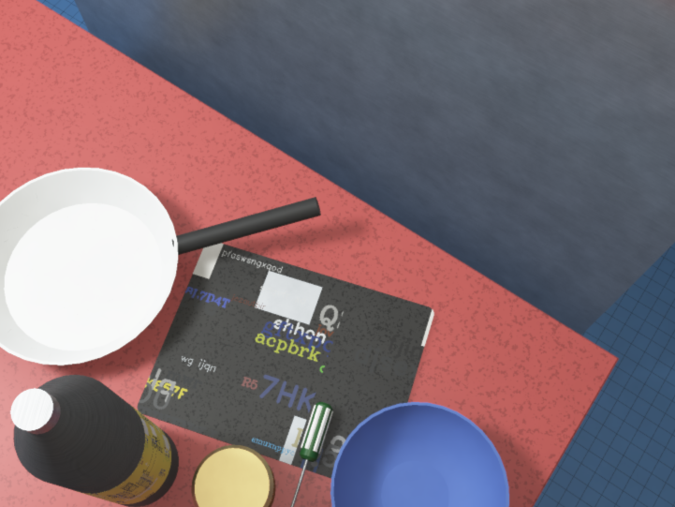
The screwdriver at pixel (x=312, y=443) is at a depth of 83 cm.
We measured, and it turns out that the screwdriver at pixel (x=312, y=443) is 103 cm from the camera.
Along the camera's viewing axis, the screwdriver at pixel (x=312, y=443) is 103 cm out.
